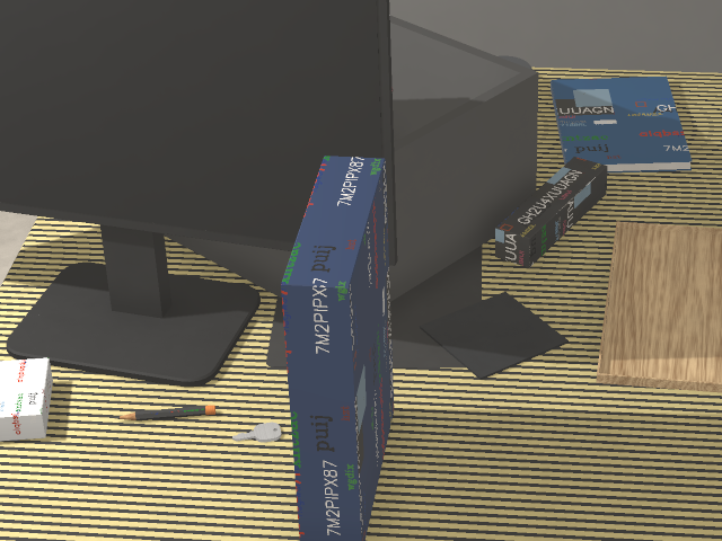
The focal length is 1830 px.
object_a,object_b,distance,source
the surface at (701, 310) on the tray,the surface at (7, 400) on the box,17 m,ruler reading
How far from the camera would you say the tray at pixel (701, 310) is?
About 1.83 m.
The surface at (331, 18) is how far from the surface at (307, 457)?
Somewhere around 0.38 m.
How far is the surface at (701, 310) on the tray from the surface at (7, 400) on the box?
It looks closer to 0.68 m, so I'd double-check that 17 m.
